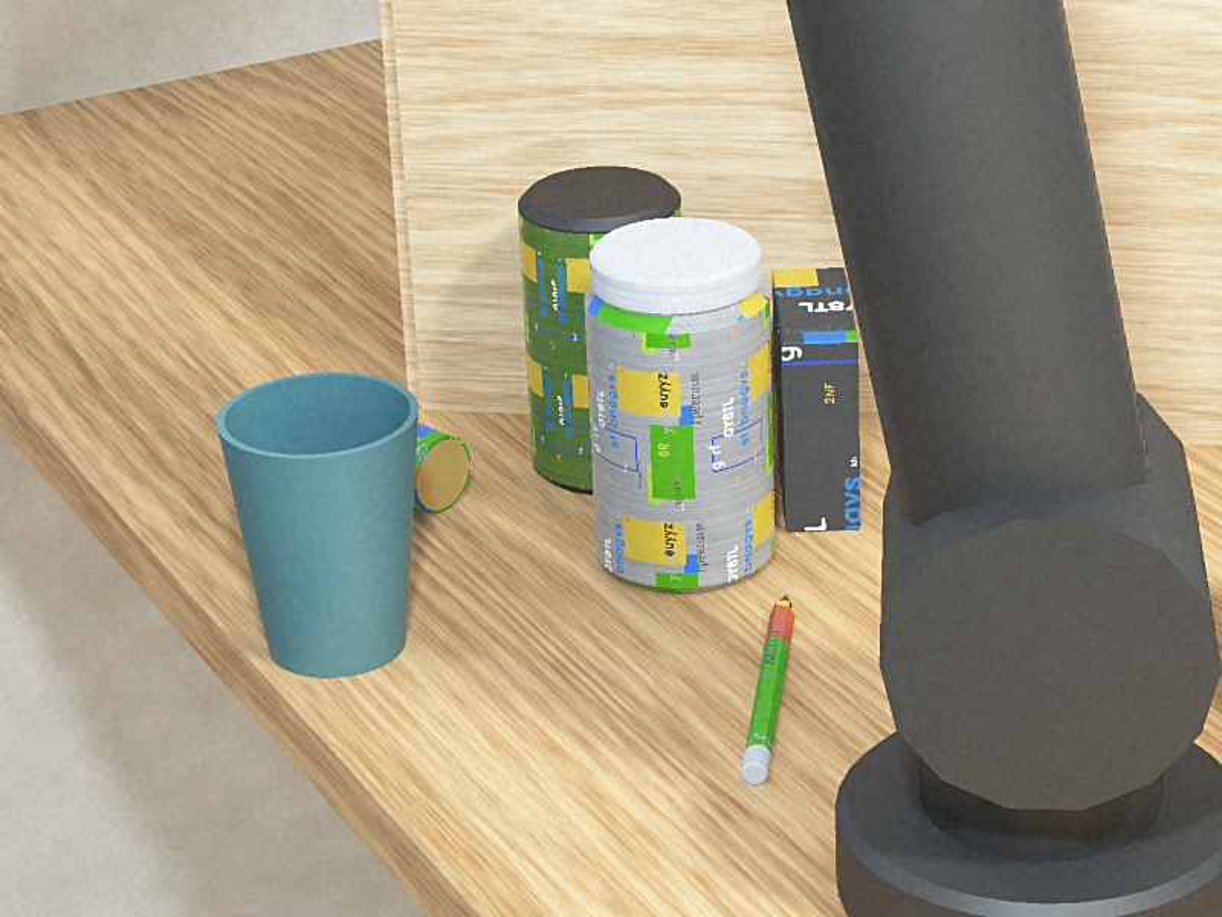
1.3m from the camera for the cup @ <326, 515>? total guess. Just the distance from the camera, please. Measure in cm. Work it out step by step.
Real span ~ 11.4 cm
Edges: (316, 373), (316, 677)
Span in the image = 677 - 373 = 304 px
Focal length ~ 3400 px
Depth = focal length * real span / span in the image = 3400 * 11.4 / 304 = 127.5 cm
